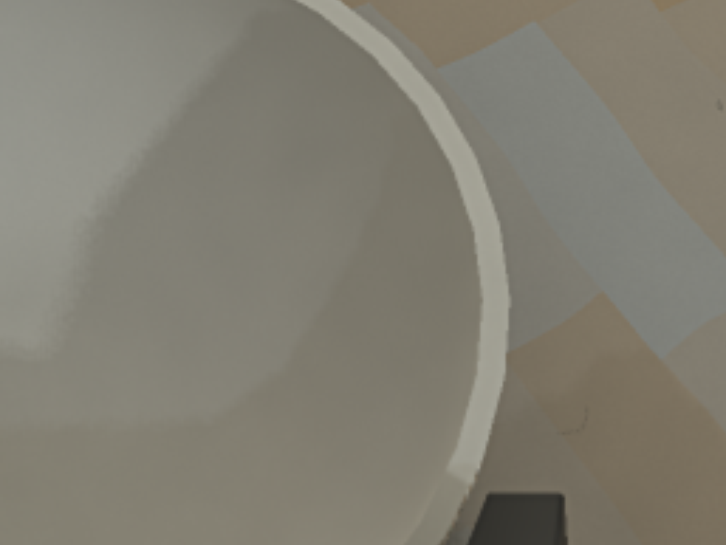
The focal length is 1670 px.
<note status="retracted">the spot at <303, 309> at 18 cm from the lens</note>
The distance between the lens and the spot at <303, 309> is 22 cm.
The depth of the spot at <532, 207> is 23 cm.
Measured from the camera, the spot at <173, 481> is 21 cm away.
